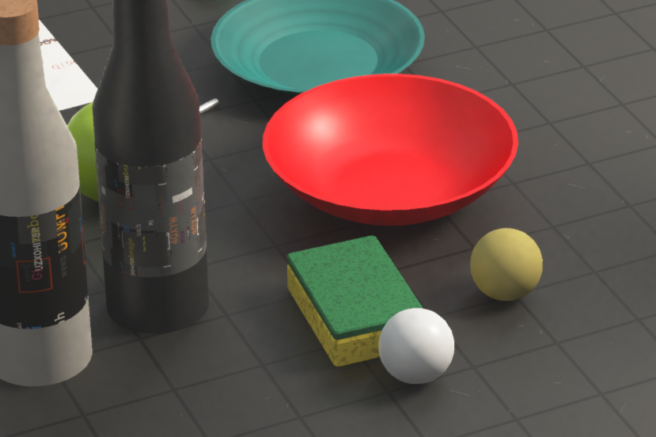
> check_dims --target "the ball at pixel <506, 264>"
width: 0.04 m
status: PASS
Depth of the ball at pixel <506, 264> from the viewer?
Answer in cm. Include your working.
Real size = 4.0 cm (your figure)
Edges: (470, 264), (542, 264)
Size in pixels = 542 - 470 = 72 px
Focal length ≈ 2890 px
Distance = focal length * real size / size in pixels = 2890 * 4.0 / 72 = 160.6 cm
